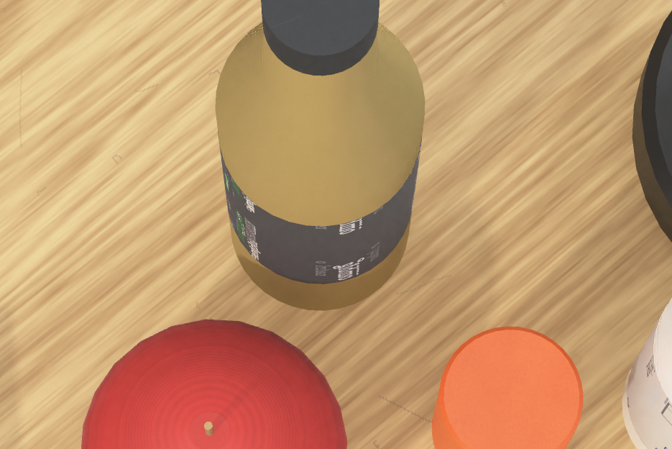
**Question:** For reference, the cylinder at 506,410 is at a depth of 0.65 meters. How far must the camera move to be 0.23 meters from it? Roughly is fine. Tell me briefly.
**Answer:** That comes to 0.42 meters.

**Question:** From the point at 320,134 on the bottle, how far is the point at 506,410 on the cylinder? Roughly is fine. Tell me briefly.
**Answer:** Straight line: 0.11 meters.

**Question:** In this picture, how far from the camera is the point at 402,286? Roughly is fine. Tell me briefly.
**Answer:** The camera is 0.71 meters from the point at 402,286.

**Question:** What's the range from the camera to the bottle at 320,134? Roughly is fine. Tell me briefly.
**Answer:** 0.58 meters from the camera.

